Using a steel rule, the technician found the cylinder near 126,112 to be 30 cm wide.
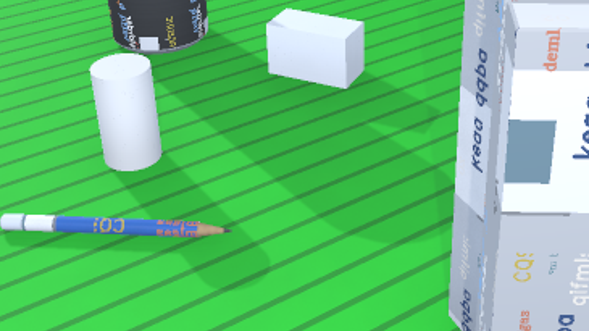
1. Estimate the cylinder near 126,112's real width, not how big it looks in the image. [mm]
That 30 cm doesn't fit this picture. I'd estimate 30 millimeters.
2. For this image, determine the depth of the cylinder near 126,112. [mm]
461 millimeters.
